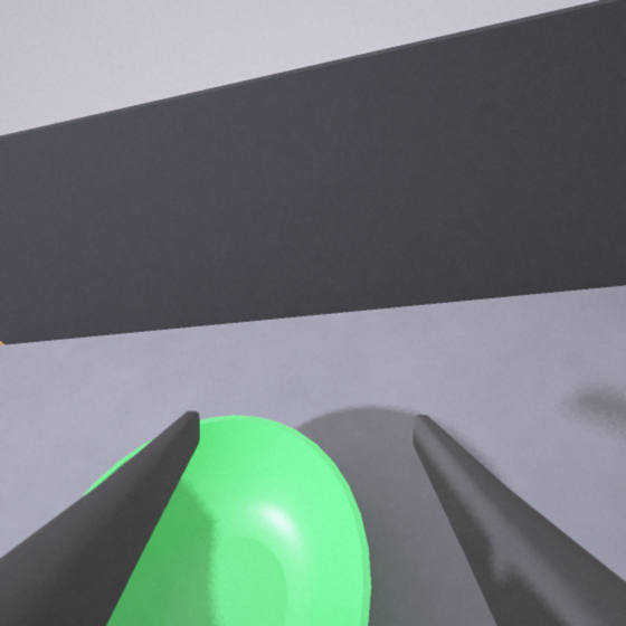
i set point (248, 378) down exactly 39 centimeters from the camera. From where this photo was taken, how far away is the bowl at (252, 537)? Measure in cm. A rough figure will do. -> 27
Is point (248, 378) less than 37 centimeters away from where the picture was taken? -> no
